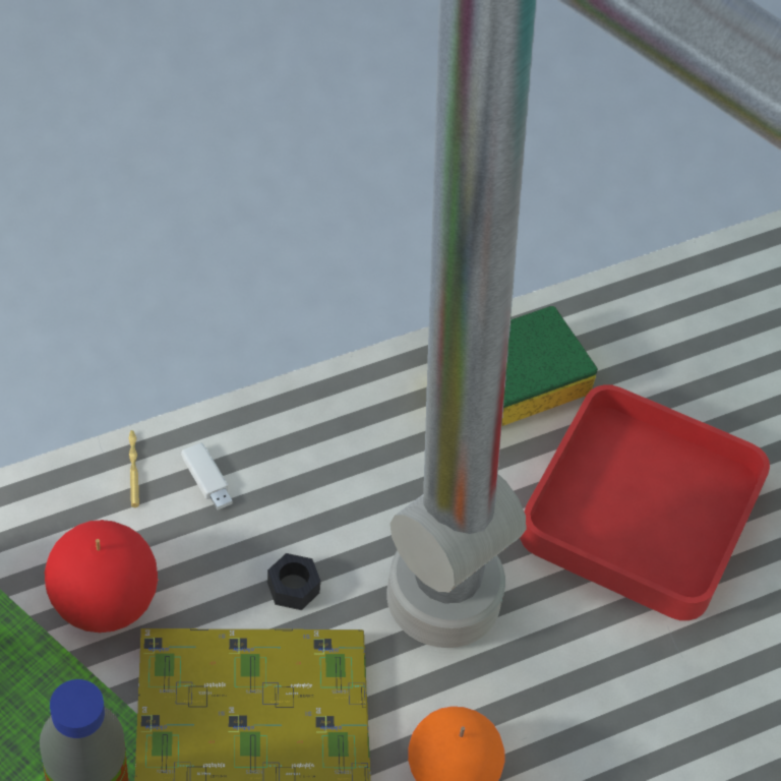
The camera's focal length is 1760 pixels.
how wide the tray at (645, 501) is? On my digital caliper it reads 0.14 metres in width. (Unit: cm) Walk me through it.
True size = 14.0 cm (as stated)
Answer: 14.0 cm
